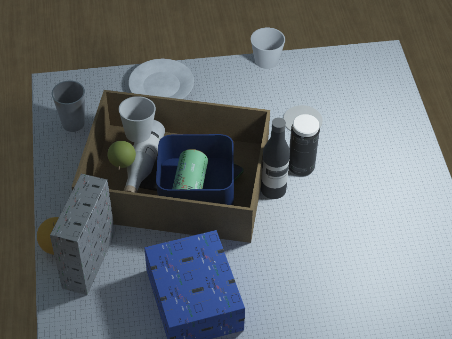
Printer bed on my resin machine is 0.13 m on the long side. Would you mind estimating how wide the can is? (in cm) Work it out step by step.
Distance ≈ 216.0 cm
Edge pixels: (177, 167), (204, 173)
Size in pixels = √((204 - 177)² + (173 - 167)²) = 28 px
Focal length ≈ 960 px
Real size = distance × size in pixels / focal length = 216.0 × 28 / 960 = 6.3 cm
